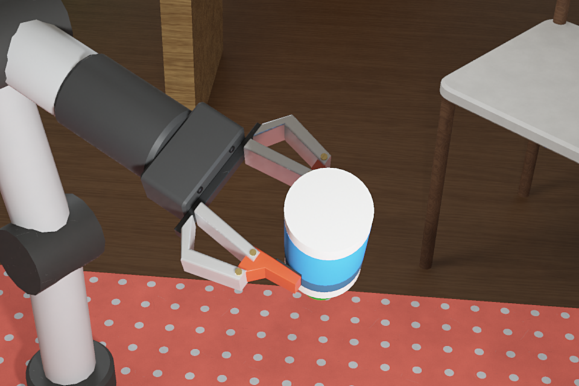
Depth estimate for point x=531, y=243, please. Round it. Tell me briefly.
Along the camera's viewing axis, point x=531, y=243 is 220 centimeters out.

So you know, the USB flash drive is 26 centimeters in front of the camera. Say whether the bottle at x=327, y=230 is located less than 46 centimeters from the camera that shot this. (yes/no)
no

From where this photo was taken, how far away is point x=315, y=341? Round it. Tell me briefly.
The distance between the lens and point x=315, y=341 is 106 centimeters.

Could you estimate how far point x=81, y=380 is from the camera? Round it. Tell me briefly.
The depth at point x=81, y=380 is 96 centimeters.

